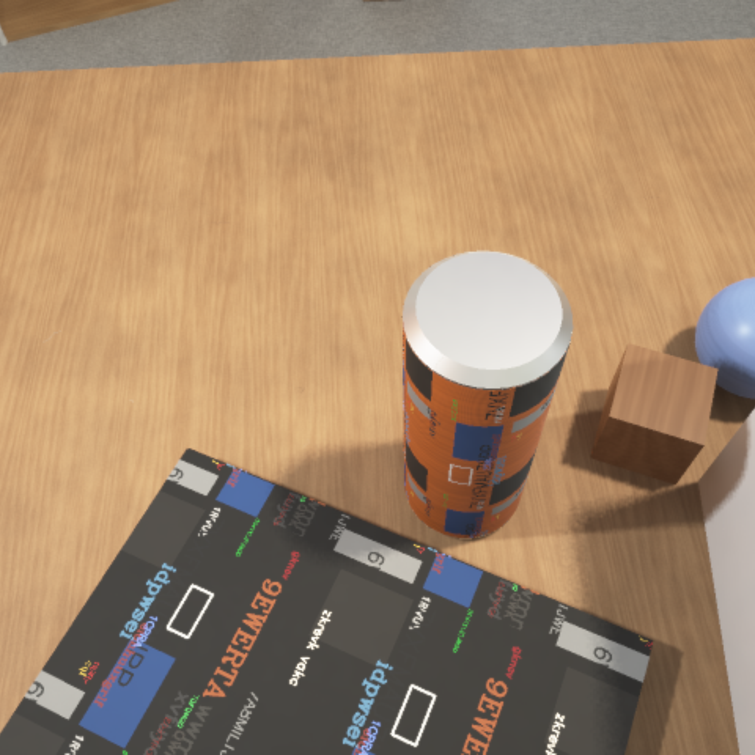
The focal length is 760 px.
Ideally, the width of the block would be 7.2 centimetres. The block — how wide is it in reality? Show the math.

Depth ≈ 32.4 cm
Opposite edges: (606, 400), (706, 429)
Size in pixels = √((706 − 606)² + (429 − 400)²) = 104 px
Physical size = depth × size in pixels / focal length = 32.4 × 104 / 760 = 4.4 cm
